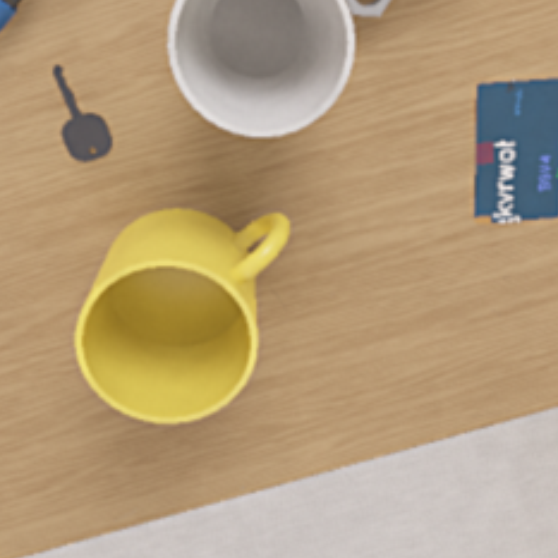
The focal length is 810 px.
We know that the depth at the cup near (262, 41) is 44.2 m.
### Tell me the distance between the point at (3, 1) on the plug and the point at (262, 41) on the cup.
13.7 cm.

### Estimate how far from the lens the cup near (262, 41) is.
44.2 m can't be right. It looks like about 44.2 cm.

